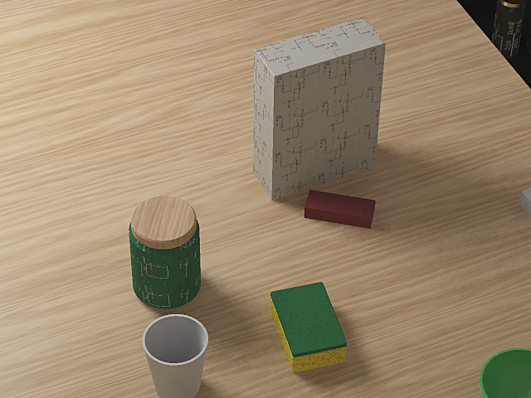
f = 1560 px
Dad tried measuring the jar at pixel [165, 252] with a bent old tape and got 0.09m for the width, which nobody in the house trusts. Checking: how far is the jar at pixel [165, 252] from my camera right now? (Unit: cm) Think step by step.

Physical size ≈ 8.5 cm
Endpoints: (130, 253), (199, 251)
Size in pixels = √((199 − 130)² + (253 − 251)²) = 69 px
Distance = focal length × physical size / size in pixels = 1560 × 8.5 / 69 = 192.2 cm
